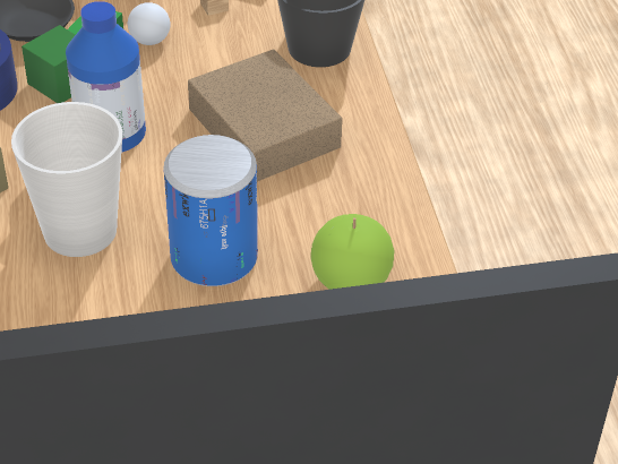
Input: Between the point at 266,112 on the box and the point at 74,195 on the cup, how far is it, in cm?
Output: 22.3
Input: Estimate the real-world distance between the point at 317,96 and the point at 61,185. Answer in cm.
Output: 28.3
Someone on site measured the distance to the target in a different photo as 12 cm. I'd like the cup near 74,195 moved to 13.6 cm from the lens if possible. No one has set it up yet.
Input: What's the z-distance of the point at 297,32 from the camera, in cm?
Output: 128.5
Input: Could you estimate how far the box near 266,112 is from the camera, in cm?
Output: 120.6
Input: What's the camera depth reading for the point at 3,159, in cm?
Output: 121.1
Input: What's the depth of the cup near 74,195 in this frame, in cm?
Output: 106.1
